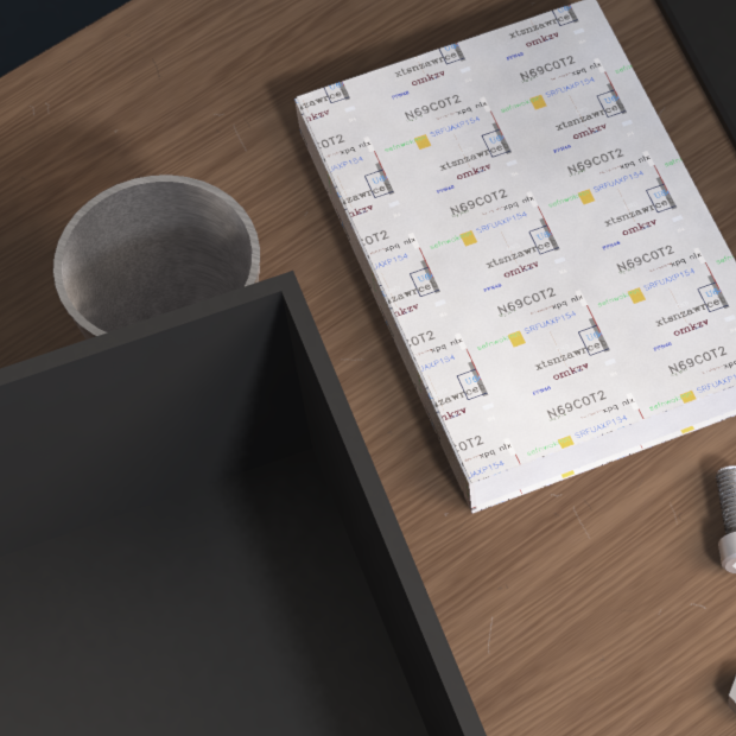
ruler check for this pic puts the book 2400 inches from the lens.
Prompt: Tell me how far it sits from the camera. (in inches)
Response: It looks closer to 42 inches, so I'd double-check that 2400 inches.

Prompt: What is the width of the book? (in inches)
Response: 6 inches.

